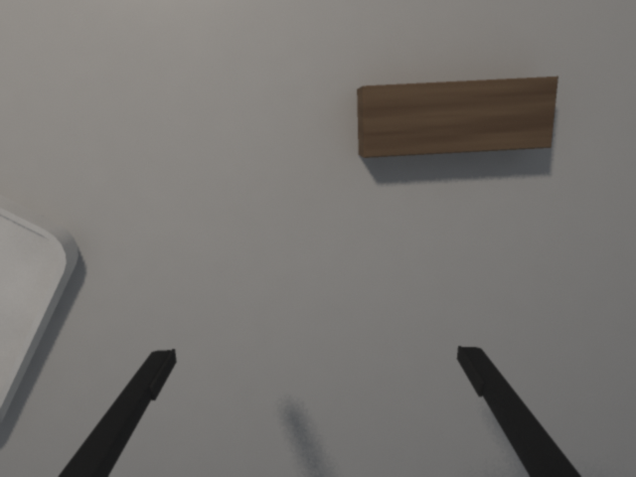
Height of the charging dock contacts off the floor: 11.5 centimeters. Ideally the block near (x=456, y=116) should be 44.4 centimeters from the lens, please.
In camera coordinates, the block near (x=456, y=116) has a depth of 18.6 centimeters.
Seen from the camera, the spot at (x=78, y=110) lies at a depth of 19.8 centimeters.
